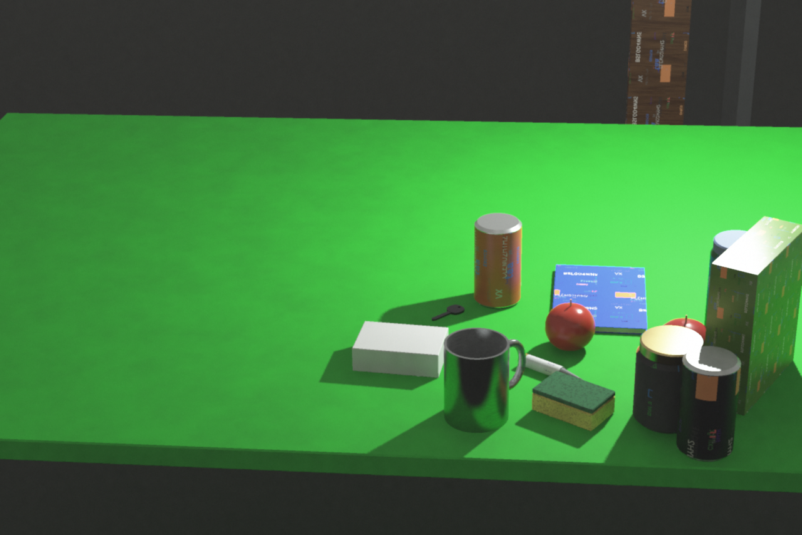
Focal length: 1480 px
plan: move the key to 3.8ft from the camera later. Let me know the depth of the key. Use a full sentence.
Relative to the camera, the key sits at a depth of 6.8ft.
